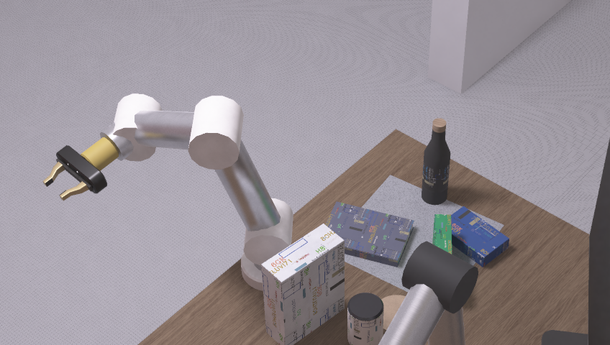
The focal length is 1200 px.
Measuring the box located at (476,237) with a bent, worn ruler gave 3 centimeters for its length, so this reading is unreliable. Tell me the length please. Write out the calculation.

Distance ≈ 267.9 cm
Edges: (451, 221), (498, 255)
Size in pixels = √((498 - 451)² + (255 - 221)²) = 58 px
Actual size = distance · size in pixels / focal length = 267.9 · 58 / 1200 = 12.9 cm
